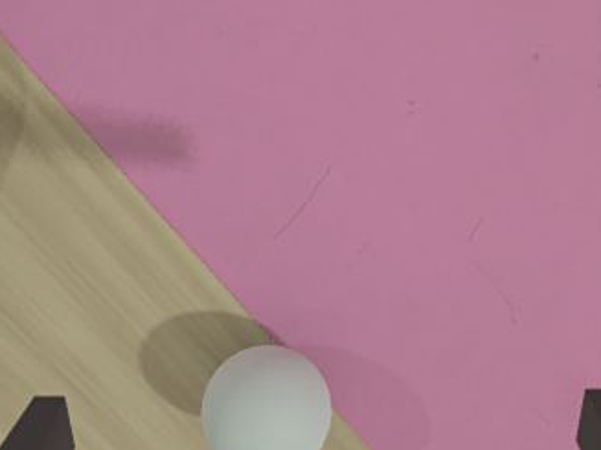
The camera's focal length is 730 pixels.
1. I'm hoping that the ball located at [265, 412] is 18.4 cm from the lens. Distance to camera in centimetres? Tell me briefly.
It's about 20.9 cm away.
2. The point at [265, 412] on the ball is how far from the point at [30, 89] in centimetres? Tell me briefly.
Looks like 11.6 cm.
